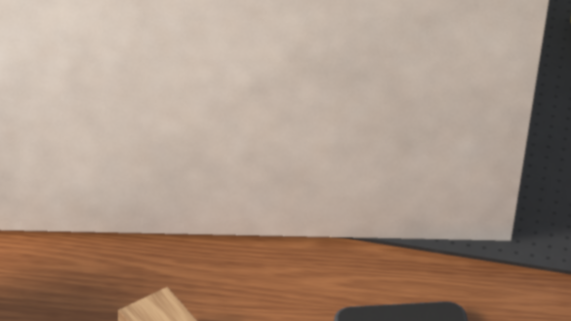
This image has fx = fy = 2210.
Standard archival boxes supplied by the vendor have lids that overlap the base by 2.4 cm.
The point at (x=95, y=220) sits 117.4 cm from the camera.
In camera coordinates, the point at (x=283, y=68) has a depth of 109.9 cm.
